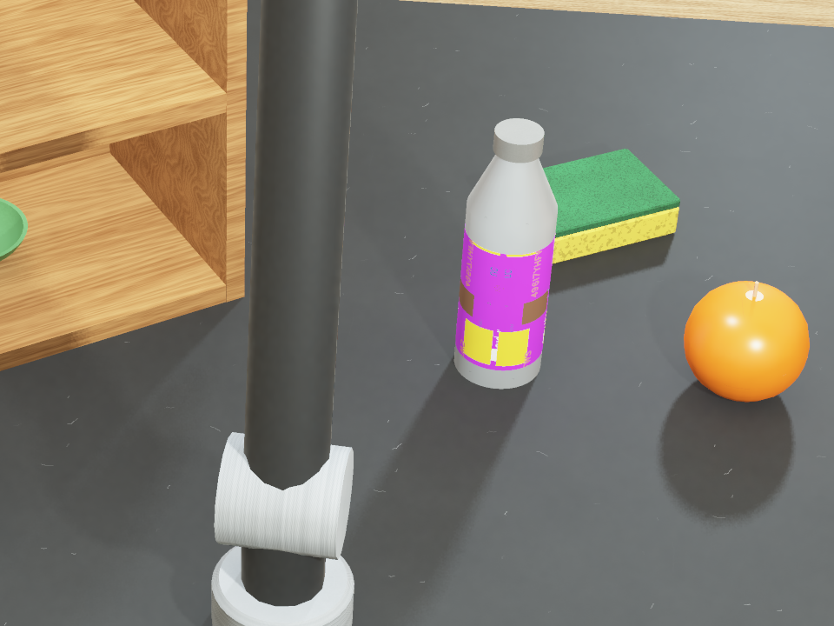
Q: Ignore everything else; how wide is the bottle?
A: roughly 0.05 m
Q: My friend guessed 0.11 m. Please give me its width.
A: roughly 0.05 m
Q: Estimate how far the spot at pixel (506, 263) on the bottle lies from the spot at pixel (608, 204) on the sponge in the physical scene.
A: roughly 0.21 m
